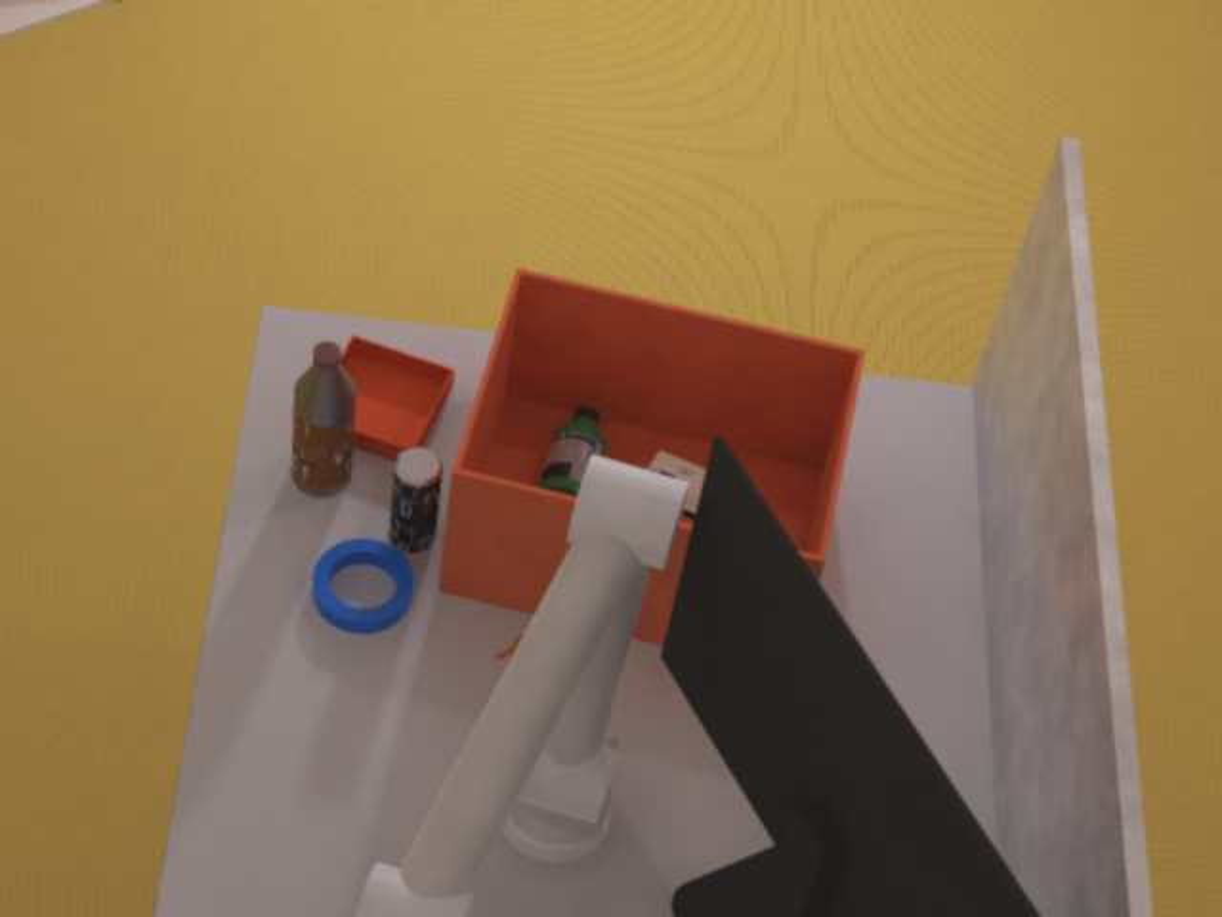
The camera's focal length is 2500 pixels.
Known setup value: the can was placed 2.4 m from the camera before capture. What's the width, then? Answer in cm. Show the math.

Depth ≈ 240.0 cm (from the question)
Opposite edges: (391, 498), (437, 502)
Size in the image = sqrt((437 - 391)^2 + (502 - 498)^2) = 46 px
Real size = depth * size in the image / focal length = 240.0 * 46 / 2500 = 4.4 cm
